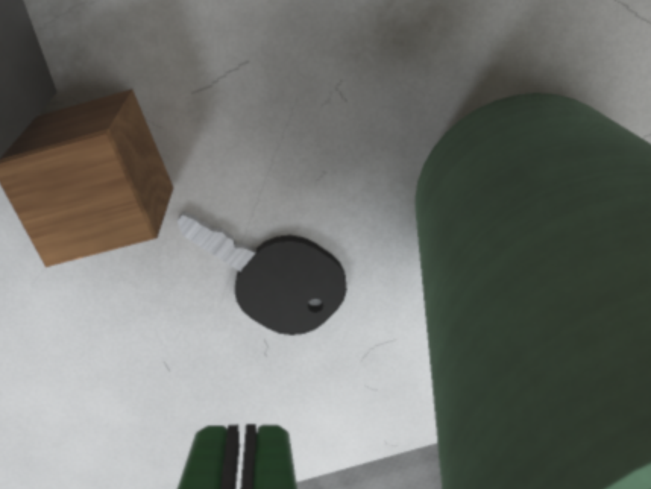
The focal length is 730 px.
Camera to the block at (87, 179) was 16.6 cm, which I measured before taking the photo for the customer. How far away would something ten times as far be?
166 cm
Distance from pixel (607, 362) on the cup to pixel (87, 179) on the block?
12 cm
